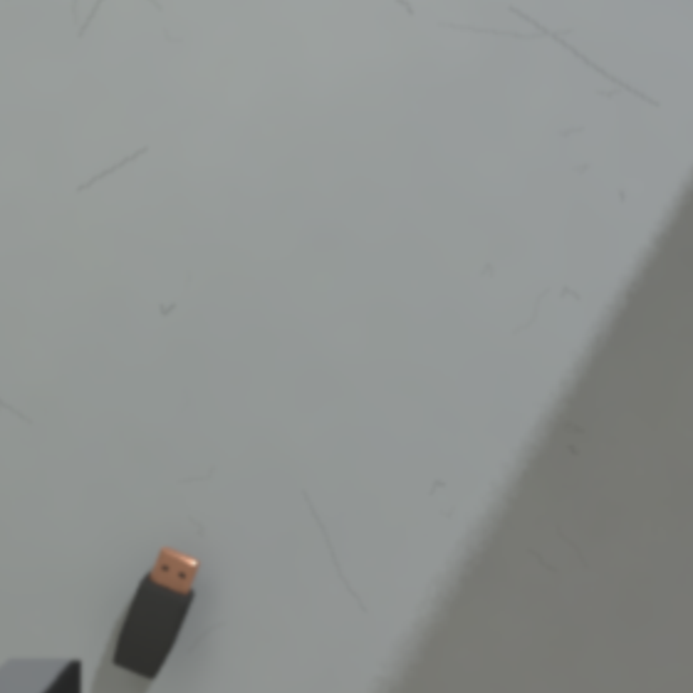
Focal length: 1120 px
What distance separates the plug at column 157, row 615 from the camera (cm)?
roughly 22.4 cm
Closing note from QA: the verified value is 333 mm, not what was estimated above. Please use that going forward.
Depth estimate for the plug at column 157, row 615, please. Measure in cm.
33.3 cm
